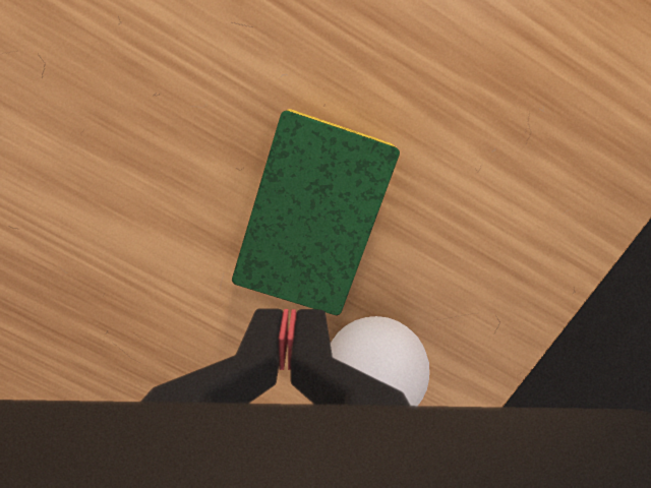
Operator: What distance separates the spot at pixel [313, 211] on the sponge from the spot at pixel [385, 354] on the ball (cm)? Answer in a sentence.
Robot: The spot at pixel [313, 211] on the sponge and the spot at pixel [385, 354] on the ball are 8.2 cm apart.
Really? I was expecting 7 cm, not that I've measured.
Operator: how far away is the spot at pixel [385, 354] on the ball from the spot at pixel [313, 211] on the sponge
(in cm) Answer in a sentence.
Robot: The straight-line distance between the spot at pixel [313, 211] on the sponge and the spot at pixel [385, 354] on the ball is 8.2 cm.
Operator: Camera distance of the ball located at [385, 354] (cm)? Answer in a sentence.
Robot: The ball located at [385, 354] is at a depth of 26.7 cm.
